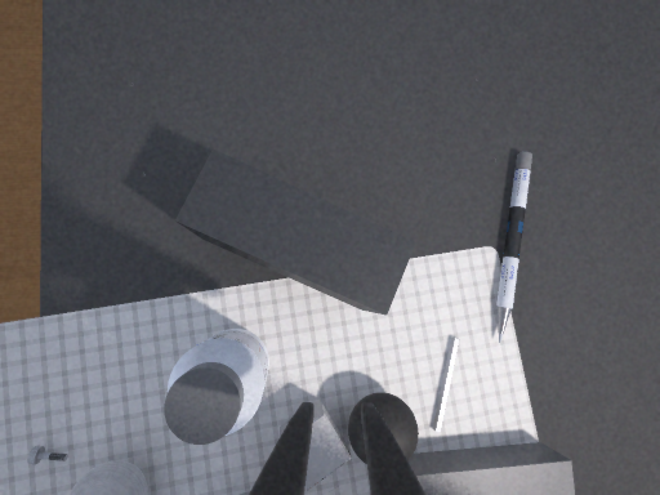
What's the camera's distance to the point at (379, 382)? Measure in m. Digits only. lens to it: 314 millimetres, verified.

0.314

